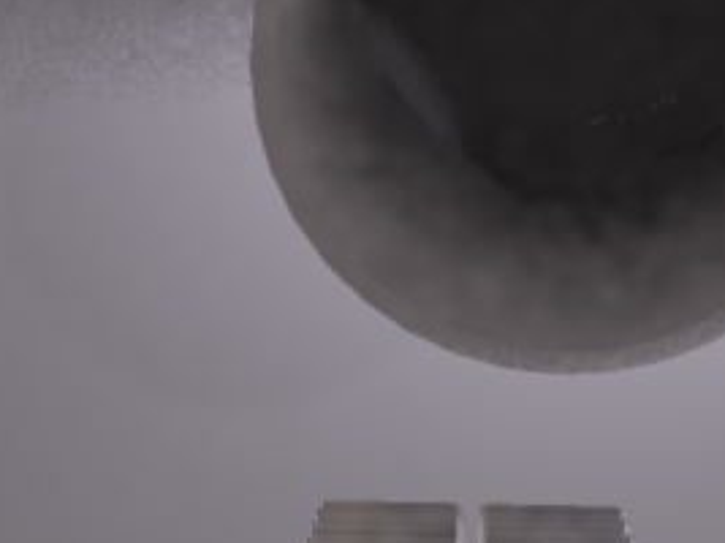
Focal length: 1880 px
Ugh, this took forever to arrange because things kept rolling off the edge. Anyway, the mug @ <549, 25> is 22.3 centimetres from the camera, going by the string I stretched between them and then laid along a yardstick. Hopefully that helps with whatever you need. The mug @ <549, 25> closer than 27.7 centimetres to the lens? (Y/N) Y
